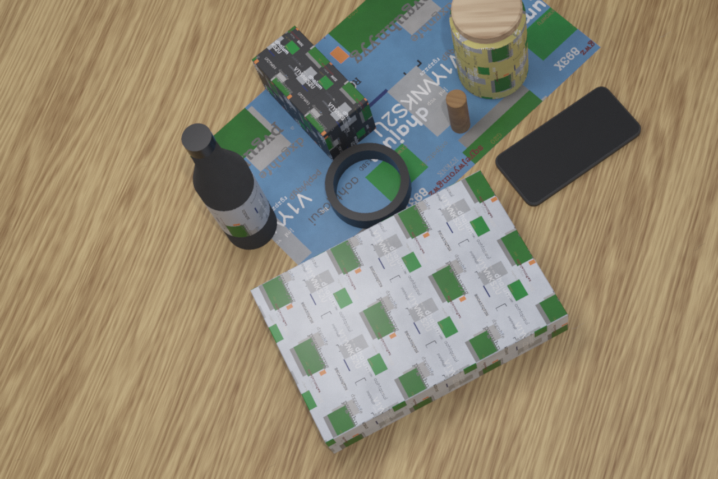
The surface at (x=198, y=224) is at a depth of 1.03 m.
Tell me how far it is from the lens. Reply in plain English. According to the information above, 1.03 m.
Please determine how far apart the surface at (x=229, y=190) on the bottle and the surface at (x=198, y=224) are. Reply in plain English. Straight line: 0.12 m.
